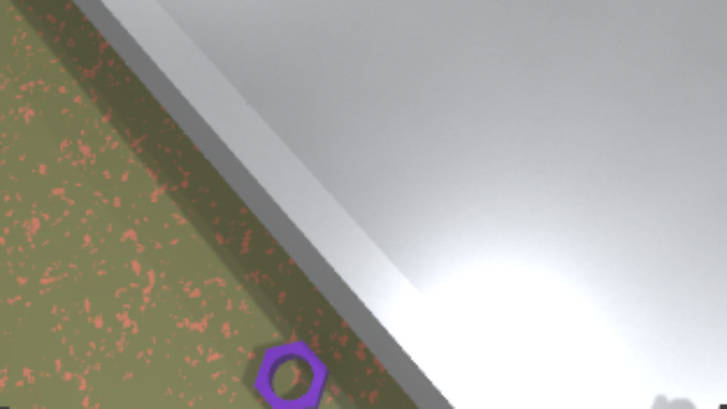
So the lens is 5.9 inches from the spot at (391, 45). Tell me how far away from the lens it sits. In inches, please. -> 5.9 inches.
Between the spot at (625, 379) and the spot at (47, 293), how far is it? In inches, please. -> 3.6 inches.
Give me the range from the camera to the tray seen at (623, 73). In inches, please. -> 5.8 inches.
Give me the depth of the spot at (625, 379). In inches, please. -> 5.1 inches.
